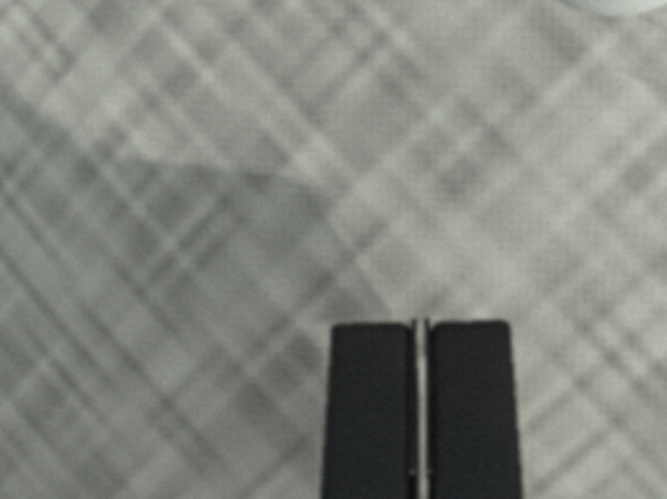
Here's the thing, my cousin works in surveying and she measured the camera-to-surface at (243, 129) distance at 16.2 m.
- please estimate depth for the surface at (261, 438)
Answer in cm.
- 16.8 cm
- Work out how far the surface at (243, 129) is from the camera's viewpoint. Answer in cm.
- It looks closer to 16.2 cm, so I'd double-check that 16.2 m.
